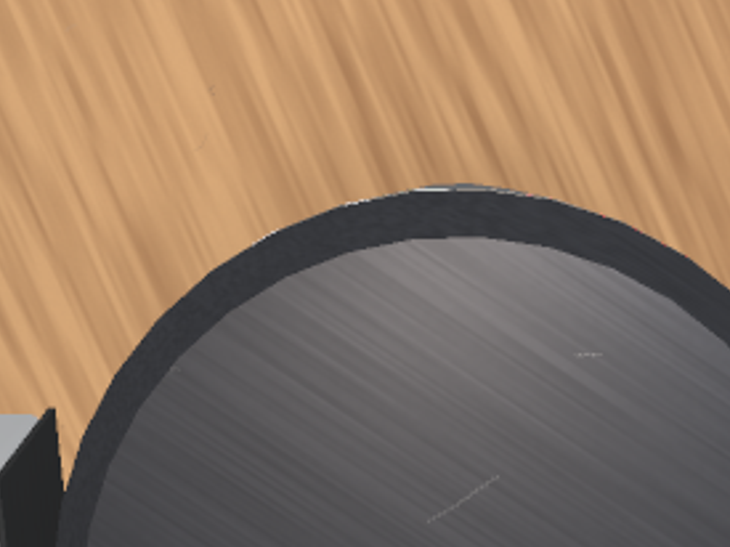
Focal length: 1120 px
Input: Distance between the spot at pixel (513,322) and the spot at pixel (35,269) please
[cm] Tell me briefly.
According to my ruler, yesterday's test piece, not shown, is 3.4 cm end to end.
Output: roughly 13.8 cm
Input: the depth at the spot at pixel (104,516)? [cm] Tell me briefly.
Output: Roughly 9.9 cm.
